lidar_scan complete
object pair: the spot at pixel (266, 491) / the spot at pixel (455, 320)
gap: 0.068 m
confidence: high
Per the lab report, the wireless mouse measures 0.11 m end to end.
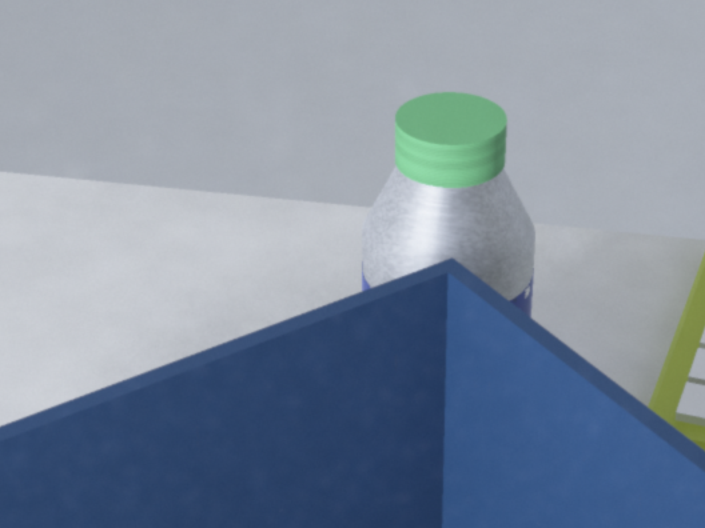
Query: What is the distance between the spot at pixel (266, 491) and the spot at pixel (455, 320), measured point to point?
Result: 0.068 m.
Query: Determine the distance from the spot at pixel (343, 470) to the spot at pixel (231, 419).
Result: About 0.046 m.
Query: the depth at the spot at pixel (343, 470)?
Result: About 0.473 m.
